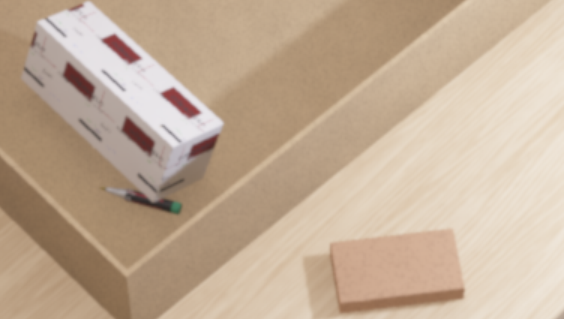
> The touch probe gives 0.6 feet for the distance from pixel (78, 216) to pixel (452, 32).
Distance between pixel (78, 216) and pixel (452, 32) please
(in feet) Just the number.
0.6
